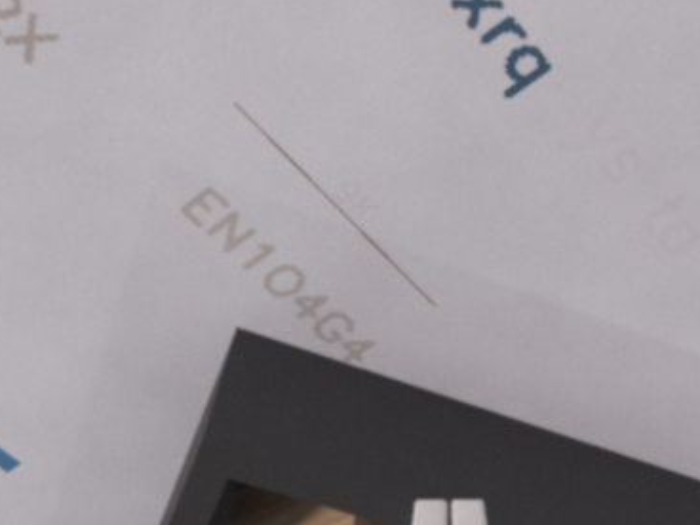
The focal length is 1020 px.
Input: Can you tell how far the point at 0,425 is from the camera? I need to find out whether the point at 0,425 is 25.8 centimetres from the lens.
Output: 25.3 centimetres
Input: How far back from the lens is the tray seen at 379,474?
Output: 20.8 centimetres
